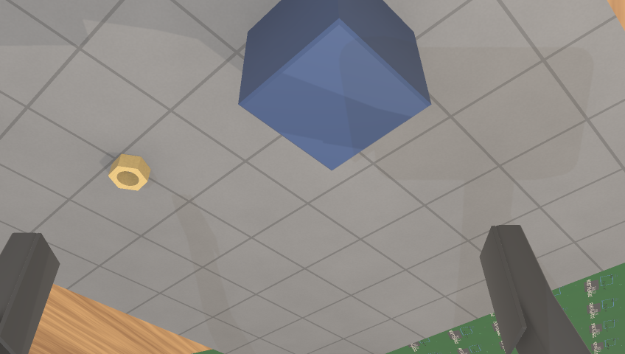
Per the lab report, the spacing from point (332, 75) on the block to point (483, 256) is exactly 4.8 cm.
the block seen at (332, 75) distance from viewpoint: 11.1 cm.
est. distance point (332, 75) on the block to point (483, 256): 4.8 cm.
